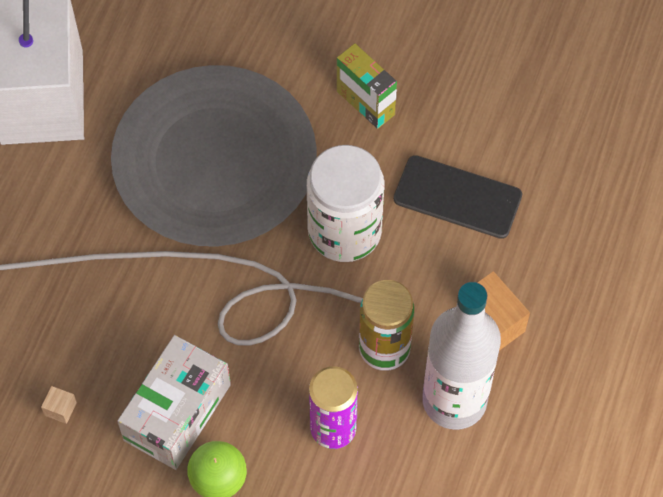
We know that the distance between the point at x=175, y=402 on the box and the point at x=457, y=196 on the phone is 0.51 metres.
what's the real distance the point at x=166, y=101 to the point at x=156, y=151 0.08 metres.
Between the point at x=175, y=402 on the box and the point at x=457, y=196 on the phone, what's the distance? 0.51 metres.
